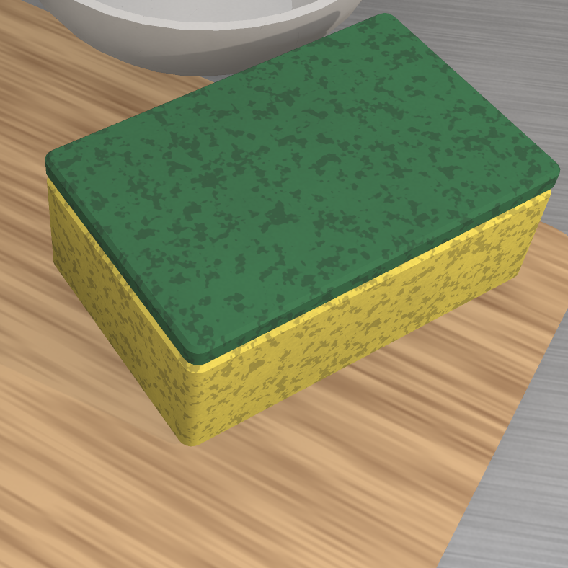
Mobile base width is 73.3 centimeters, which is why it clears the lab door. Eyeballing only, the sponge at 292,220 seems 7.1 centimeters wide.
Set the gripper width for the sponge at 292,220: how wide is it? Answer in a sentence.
The width of the sponge at 292,220 is 7.3 centimeters.
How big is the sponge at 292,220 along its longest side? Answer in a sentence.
Along its longest axis, the sponge at 292,220 measures 10.5 centimeters.
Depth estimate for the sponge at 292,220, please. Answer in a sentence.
The depth at the sponge at 292,220 is 25.5 centimeters.
